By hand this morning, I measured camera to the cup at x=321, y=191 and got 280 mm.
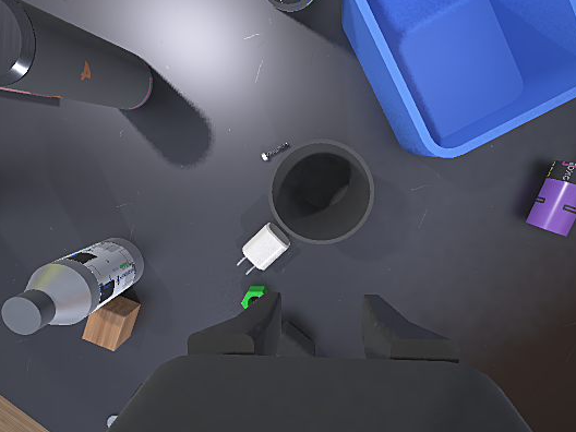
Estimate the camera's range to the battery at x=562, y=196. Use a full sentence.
The battery at x=562, y=196 has a depth from the camera of 233 mm.
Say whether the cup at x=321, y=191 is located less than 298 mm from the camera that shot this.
Yes
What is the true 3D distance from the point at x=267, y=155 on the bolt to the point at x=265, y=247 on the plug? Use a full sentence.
The 3D distance between the point at x=267, y=155 on the bolt and the point at x=265, y=247 on the plug comes to 78 mm.
